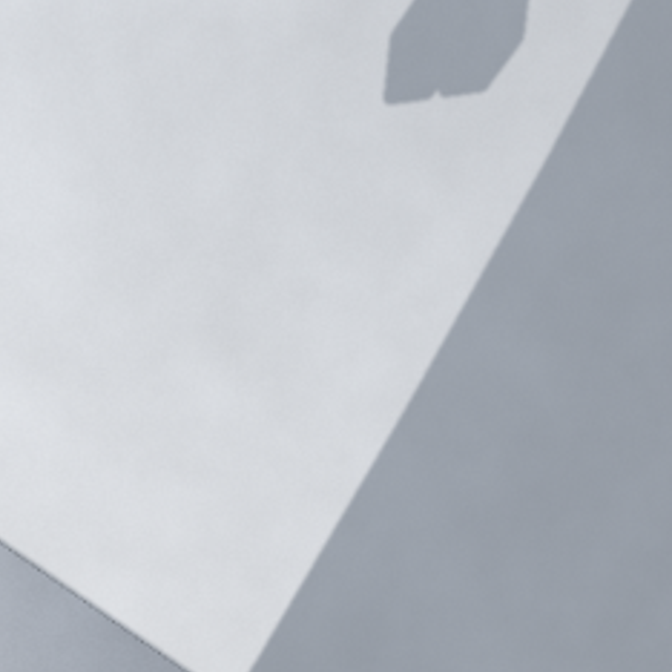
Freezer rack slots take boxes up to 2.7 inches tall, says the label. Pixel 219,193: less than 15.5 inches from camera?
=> yes
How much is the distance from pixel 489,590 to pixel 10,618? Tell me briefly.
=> About 5.1 inches apart.
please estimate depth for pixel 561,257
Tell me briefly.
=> Its depth is about 11.6 inches.
